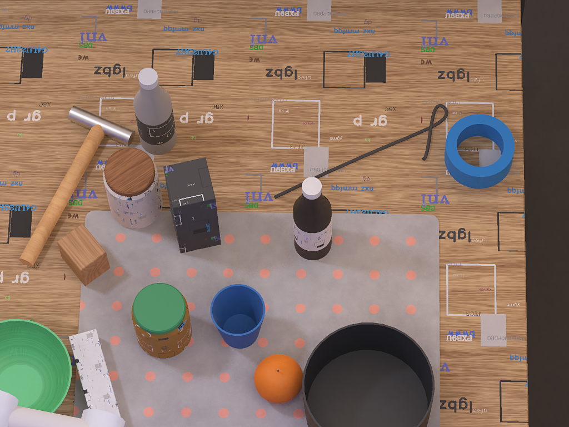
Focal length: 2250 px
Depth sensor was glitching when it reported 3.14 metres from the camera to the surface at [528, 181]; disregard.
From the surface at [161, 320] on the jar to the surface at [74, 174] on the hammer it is 0.34 metres.
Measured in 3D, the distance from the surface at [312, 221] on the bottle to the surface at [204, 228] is 0.18 metres.
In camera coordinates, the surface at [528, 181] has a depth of 4.34 metres.
